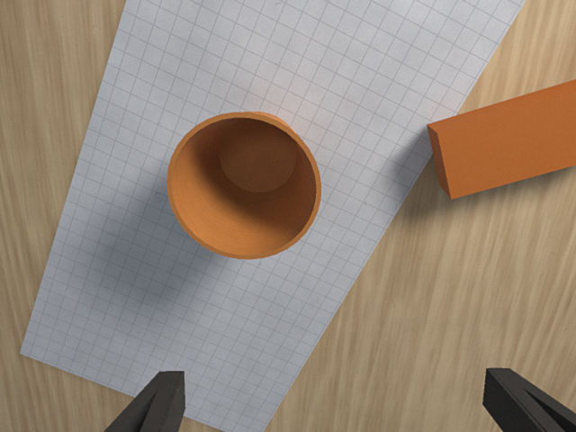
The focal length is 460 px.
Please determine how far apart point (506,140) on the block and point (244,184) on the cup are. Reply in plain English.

Around 187 mm, point to point.

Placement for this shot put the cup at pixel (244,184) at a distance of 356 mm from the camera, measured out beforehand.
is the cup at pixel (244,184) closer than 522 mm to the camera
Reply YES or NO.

YES

